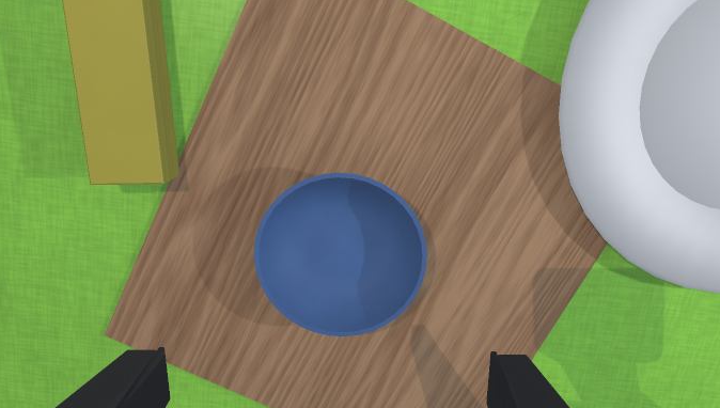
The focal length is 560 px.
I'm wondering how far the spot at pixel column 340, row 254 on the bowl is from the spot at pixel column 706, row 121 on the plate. 9.8 in
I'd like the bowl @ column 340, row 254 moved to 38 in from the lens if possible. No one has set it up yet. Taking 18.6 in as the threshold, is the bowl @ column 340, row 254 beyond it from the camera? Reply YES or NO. NO
